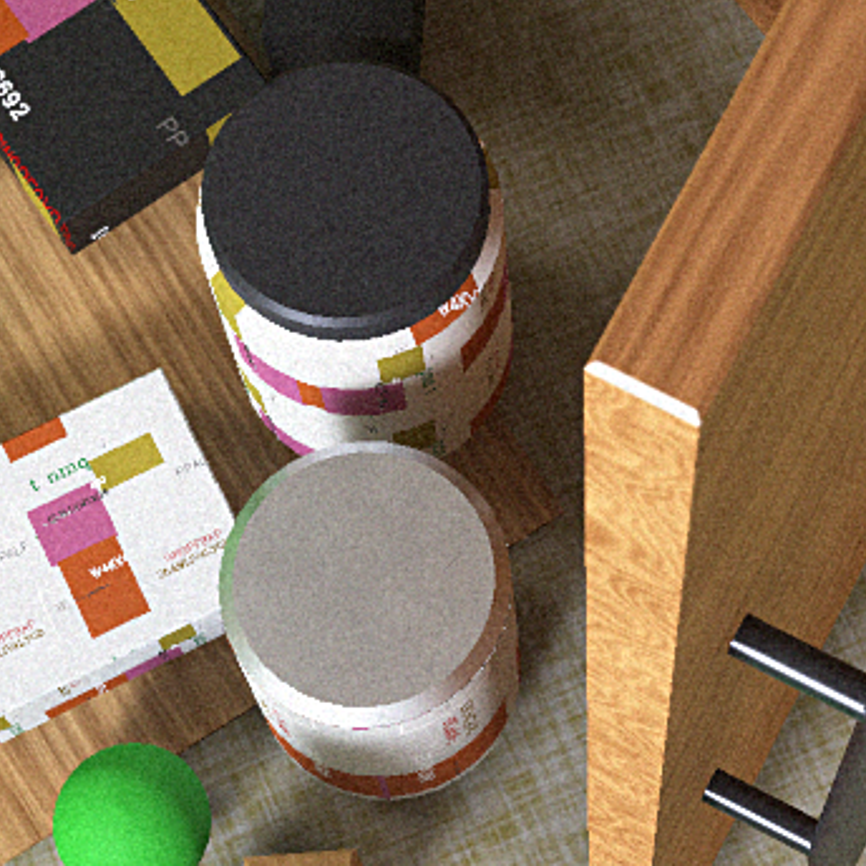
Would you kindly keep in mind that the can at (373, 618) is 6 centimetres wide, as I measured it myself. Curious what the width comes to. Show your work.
Real size: about 6.0 cm (as stated)
There's nothing to calculate: the width is 6.0 cm.
